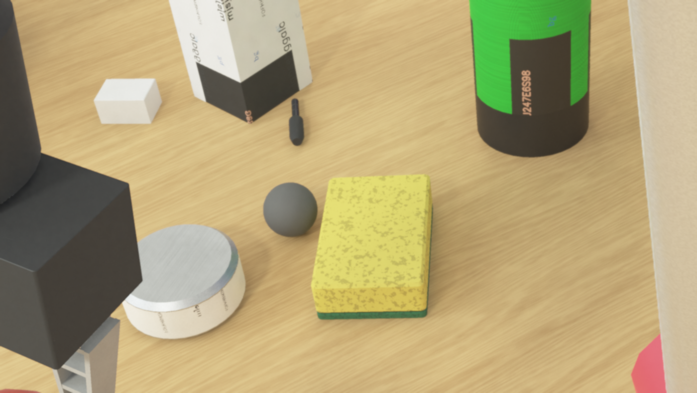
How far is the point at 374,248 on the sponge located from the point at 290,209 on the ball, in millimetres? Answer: Somewhere around 76 millimetres.
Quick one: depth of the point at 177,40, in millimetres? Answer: Close to 1026 millimetres.
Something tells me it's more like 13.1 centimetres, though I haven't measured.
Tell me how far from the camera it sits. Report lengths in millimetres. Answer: Approximately 1026 millimetres.
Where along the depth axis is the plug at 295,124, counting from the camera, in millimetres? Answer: The plug at 295,124 sits about 873 millimetres away.
